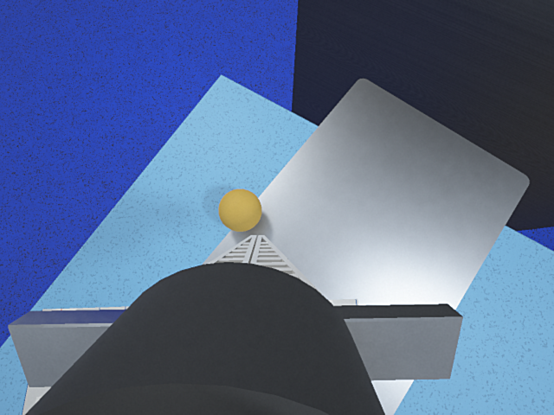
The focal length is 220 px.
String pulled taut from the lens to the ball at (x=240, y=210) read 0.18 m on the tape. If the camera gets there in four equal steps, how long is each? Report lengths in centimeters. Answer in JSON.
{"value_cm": 4.5}
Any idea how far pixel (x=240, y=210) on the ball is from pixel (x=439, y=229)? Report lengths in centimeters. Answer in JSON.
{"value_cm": 18.8}
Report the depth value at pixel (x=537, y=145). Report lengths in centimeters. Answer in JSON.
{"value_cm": 32.2}
